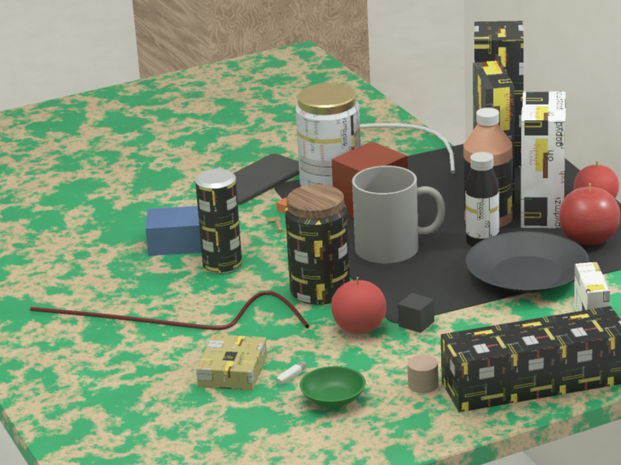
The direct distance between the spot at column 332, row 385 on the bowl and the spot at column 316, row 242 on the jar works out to 0.22 m.
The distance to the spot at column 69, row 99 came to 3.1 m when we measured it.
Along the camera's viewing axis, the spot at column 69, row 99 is 3.1 m out.
